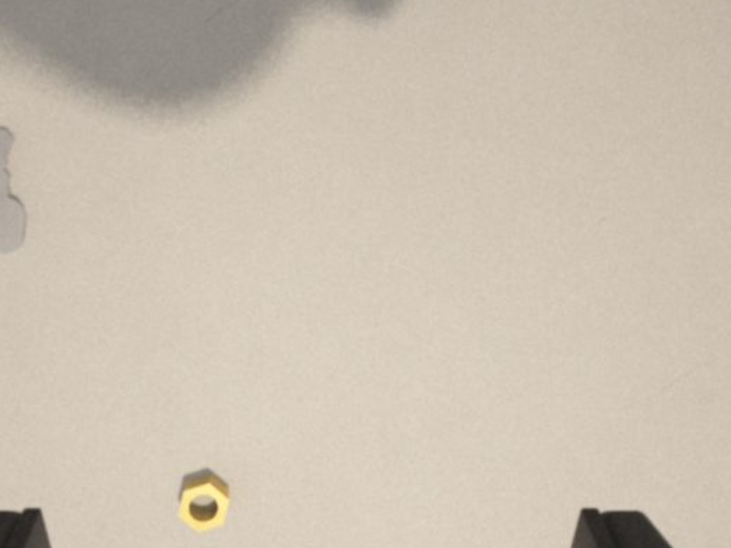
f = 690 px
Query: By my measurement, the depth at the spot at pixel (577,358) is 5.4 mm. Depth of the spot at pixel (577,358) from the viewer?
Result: About 319 mm, going by the photo. Is 5.4 mm a typo?
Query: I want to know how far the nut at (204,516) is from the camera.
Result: 298 mm
